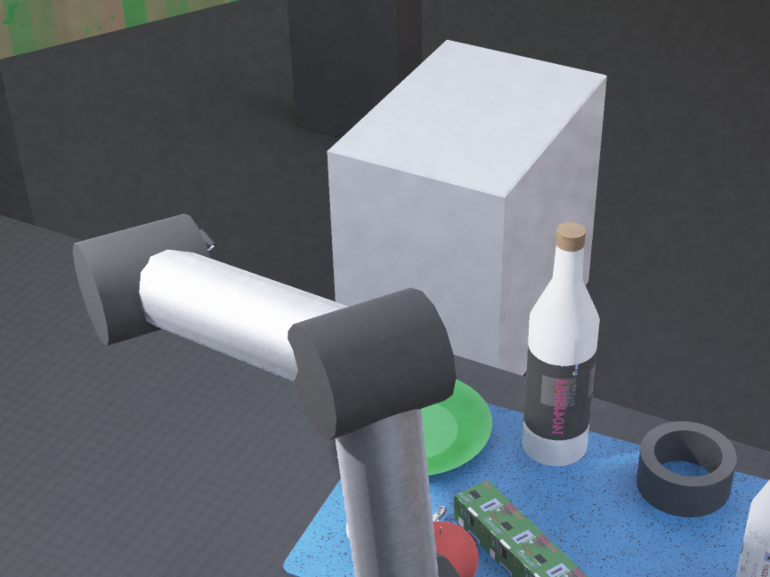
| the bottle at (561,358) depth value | 1.5 m. |
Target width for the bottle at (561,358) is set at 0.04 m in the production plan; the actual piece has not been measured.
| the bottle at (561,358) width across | 0.07 m. |
